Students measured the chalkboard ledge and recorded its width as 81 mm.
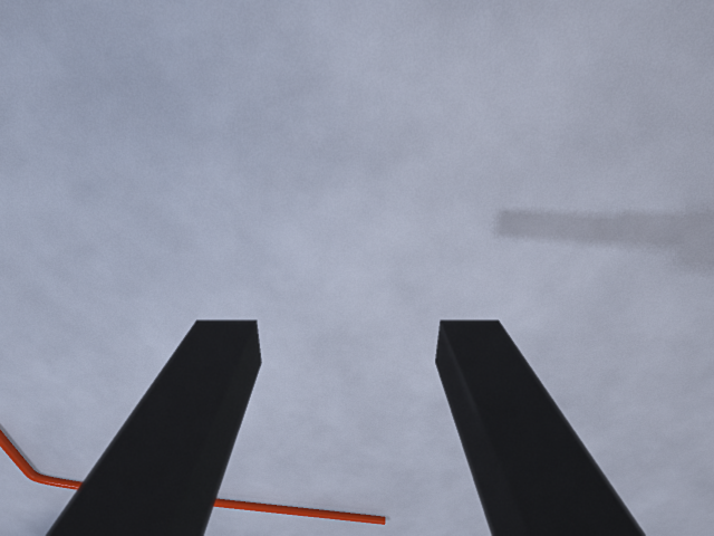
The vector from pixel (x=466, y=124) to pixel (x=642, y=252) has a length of 112 mm.
